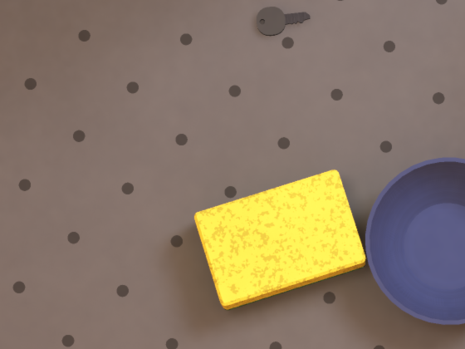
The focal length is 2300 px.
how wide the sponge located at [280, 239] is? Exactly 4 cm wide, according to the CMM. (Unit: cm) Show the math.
Real size ≈ 4.0 cm, as given
Answer: 4.0 cm
